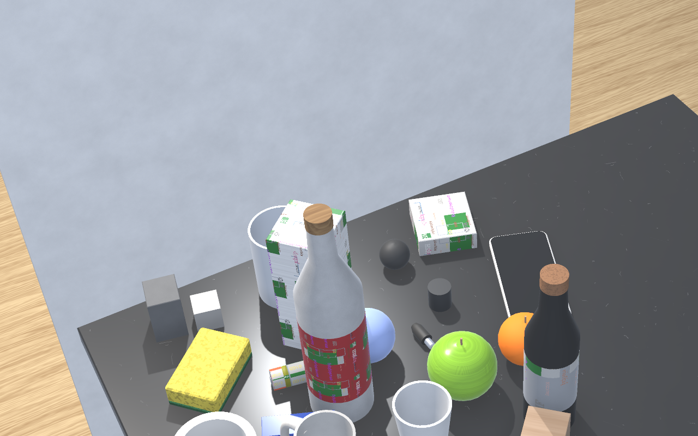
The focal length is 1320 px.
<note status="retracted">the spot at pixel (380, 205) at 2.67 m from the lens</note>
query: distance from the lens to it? 2.2 m.
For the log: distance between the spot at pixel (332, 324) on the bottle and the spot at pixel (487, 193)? 0.46 m.
